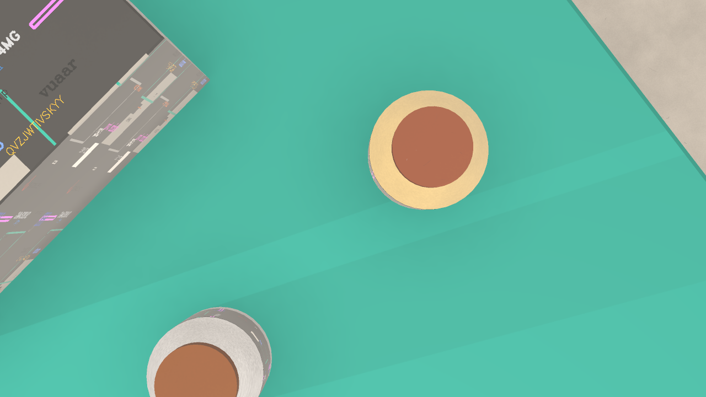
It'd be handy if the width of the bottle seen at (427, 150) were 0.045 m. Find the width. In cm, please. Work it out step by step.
Distance ~ 74.4 cm
Endpoints: (368, 149), (488, 149)
Apparent size = 488 - 368 = 120 px
Focal length ~ 1930 px
Real size = distance * apparent size / focal length = 74.4 * 120 / 1930 = 4.6 cm
